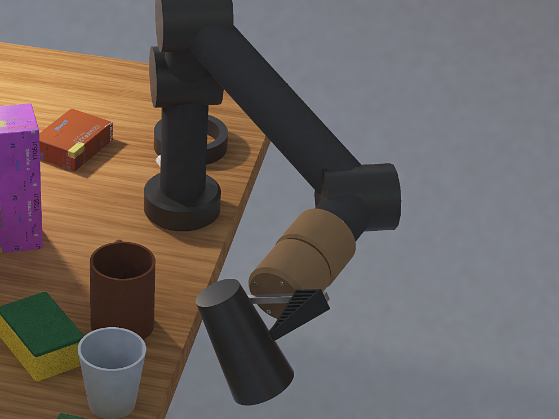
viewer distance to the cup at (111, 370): 1.63 meters
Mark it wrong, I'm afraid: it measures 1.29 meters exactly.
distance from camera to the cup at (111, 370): 1.29 meters
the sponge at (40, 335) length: 0.08 meters
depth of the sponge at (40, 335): 1.37 meters
